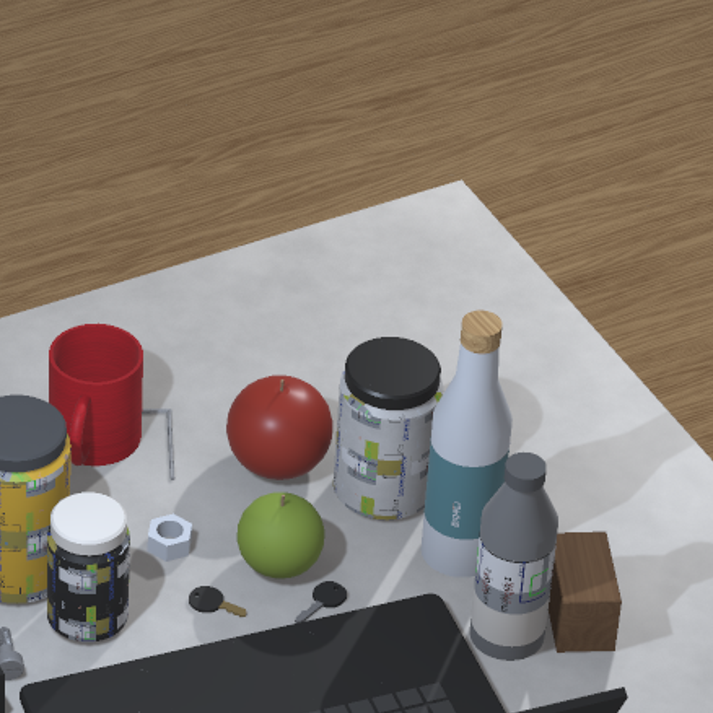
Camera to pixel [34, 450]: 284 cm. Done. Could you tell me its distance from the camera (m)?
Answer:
2.84 metres
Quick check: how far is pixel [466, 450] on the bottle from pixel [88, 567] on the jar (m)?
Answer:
about 0.3 metres
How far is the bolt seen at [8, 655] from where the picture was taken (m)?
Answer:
about 2.86 metres
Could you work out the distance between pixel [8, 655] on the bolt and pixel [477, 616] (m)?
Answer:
about 0.35 metres
